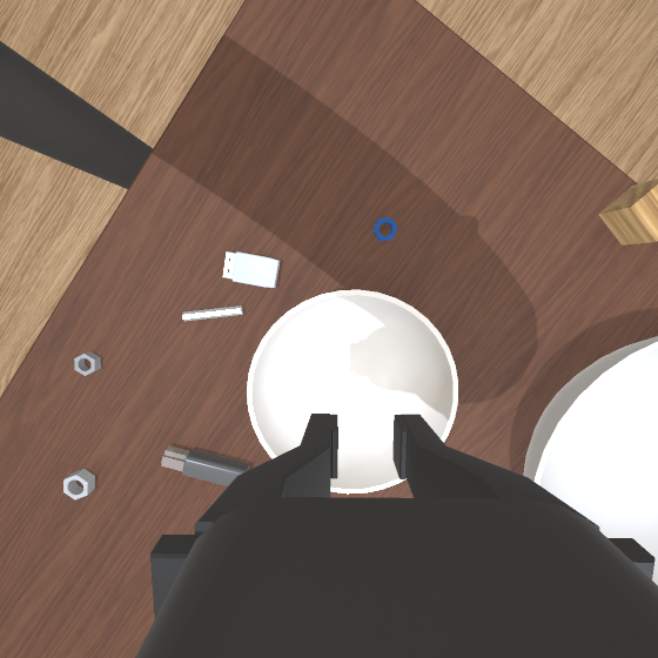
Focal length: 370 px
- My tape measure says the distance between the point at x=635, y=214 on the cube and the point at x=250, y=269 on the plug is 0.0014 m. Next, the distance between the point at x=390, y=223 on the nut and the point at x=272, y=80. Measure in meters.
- 0.11 m
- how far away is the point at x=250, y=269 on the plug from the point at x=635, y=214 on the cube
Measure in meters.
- Roughly 0.221 m. The 0.0014 m figure must have the wrong number or unit.
